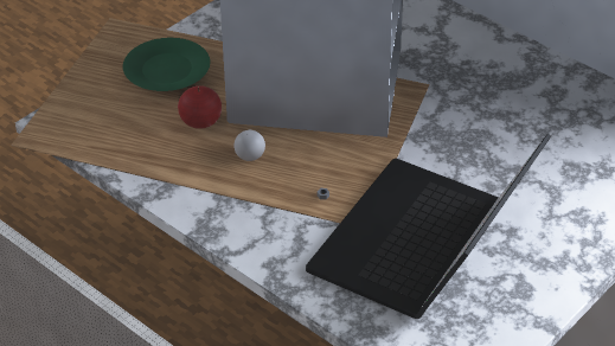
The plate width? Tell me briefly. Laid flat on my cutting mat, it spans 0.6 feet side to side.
The answer is 0.6 feet.

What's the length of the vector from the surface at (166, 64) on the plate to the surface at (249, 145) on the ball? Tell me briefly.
It comes to 1.2 feet.

